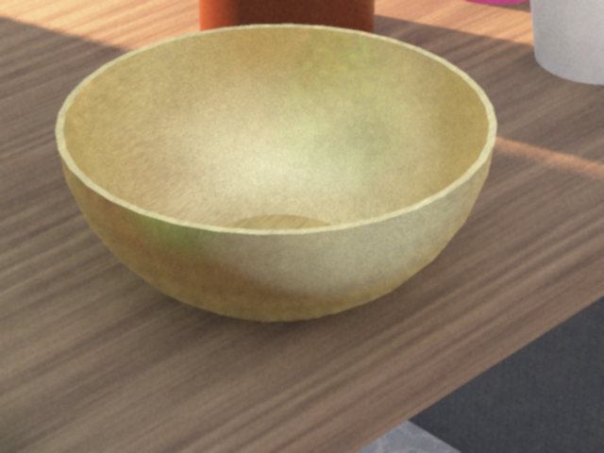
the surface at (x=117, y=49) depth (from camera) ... 36.7 inches
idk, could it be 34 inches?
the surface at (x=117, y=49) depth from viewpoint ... 36.7 inches
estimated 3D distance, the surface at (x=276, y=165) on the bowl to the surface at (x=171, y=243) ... 5.7 inches
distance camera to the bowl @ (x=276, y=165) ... 31.4 inches
